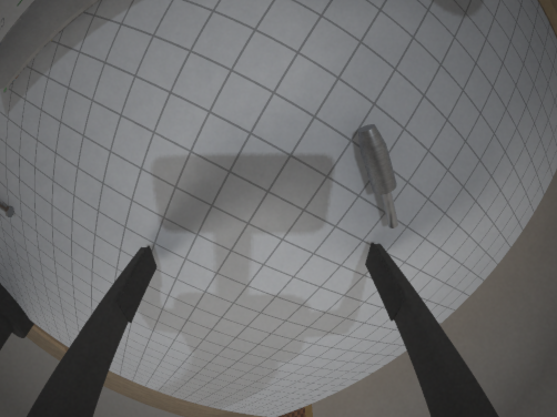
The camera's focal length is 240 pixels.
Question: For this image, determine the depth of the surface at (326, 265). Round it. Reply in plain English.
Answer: I'd estimate 10 centimetres.

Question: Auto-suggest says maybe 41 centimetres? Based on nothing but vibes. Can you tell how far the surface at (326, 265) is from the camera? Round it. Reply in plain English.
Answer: Depth: 10 centimetres.

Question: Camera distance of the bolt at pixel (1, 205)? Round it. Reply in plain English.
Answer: Roughly 7 centimetres.

